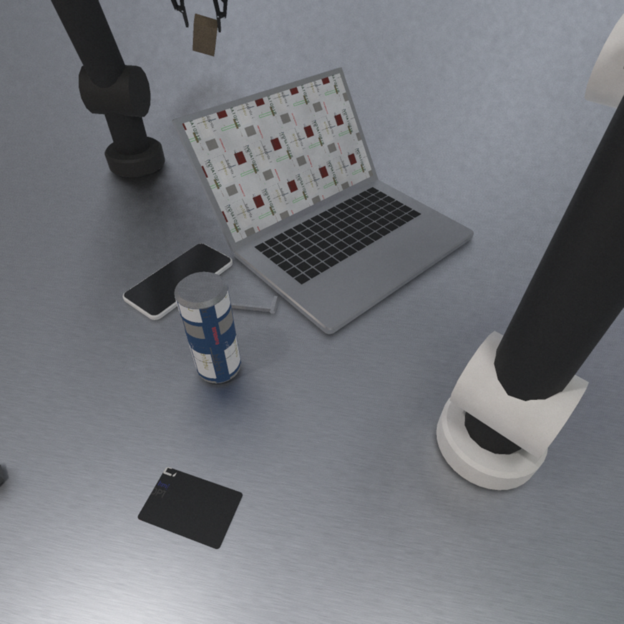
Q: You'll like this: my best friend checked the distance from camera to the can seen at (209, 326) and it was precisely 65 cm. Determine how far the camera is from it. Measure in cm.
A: 65
